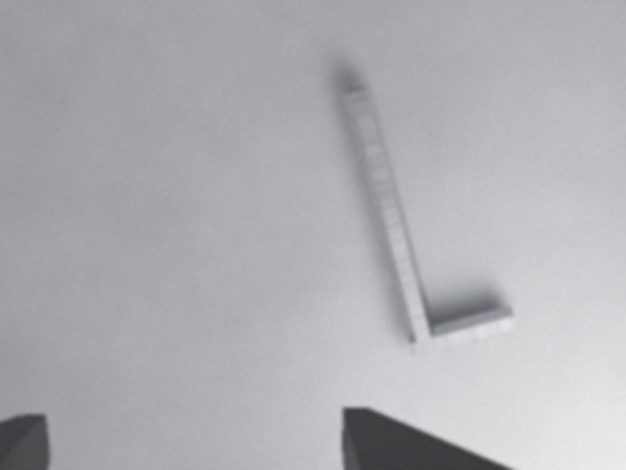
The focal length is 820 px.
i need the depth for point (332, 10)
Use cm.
About 24.3 cm.
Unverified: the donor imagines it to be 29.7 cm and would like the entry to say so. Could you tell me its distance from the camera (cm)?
About 24.3 cm.
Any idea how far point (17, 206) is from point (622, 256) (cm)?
About 19.2 cm.
